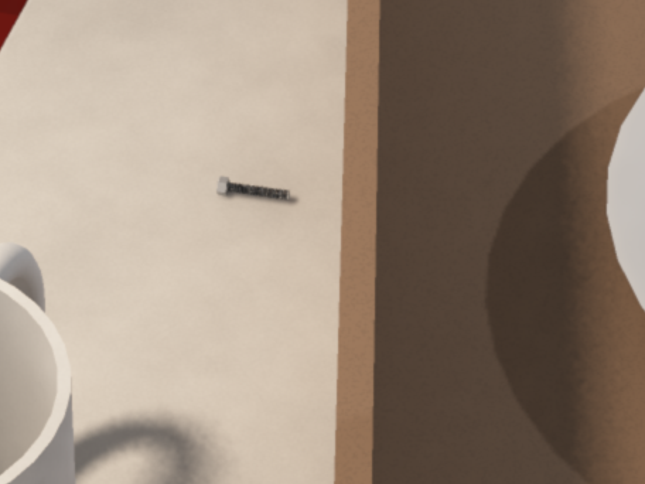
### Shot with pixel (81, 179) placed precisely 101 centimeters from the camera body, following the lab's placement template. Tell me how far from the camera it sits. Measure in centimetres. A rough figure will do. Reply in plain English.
Based on your figure, 101 centimeters.

